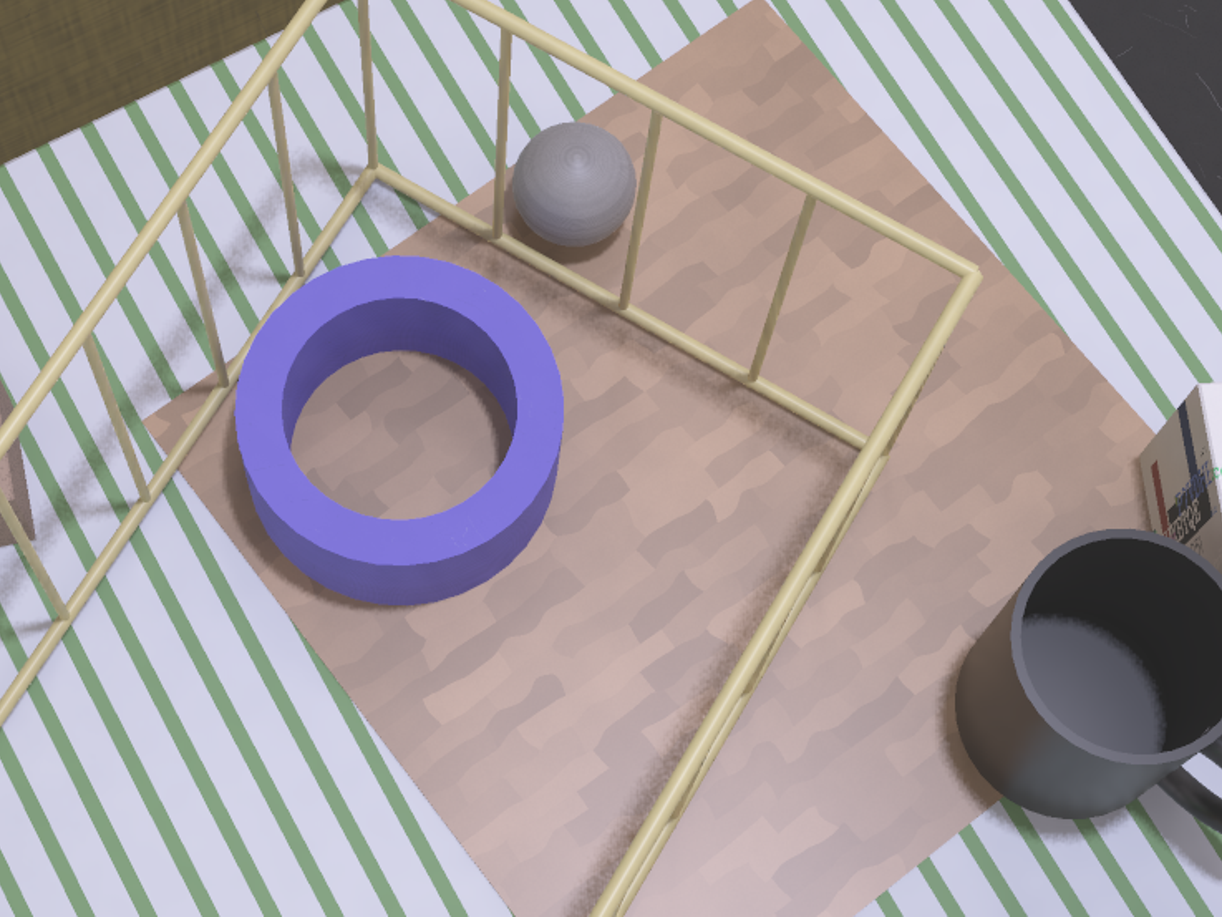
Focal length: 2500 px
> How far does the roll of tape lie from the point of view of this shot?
Approximately 33 inches.
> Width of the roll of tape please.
Approximately 4.1 inches.
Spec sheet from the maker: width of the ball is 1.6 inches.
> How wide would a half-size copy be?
0.8 inches.
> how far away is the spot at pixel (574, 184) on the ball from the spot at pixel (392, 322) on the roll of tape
Approximately 3 inches.
